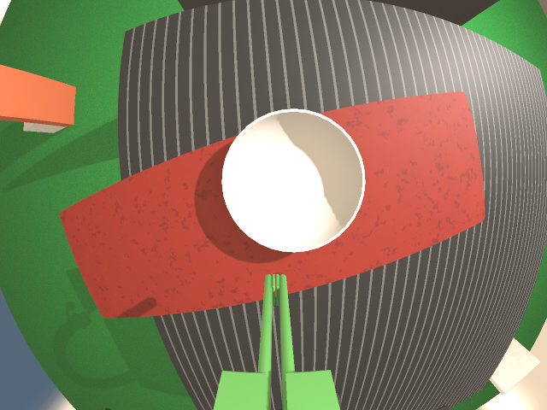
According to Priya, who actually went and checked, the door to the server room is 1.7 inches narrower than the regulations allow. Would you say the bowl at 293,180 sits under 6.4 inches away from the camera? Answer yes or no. No.
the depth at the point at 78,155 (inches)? 46.9
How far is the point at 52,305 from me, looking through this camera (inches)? 56.9
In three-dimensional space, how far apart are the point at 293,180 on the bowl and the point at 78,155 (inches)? 68.2
